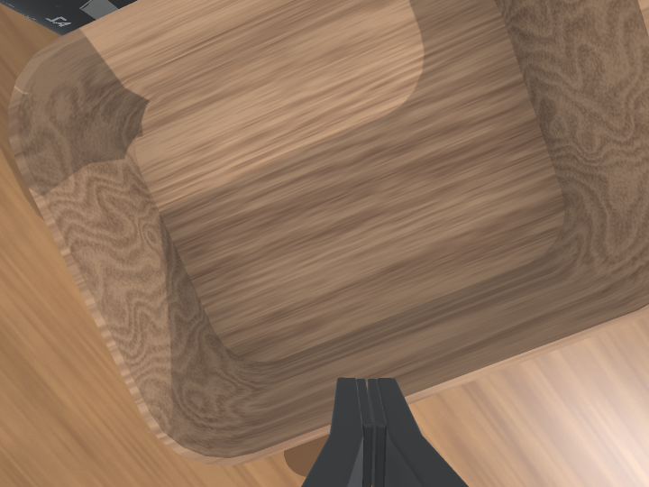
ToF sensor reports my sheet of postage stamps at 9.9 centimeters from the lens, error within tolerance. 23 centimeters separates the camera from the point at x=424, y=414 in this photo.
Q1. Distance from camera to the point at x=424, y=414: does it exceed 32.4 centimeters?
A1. no

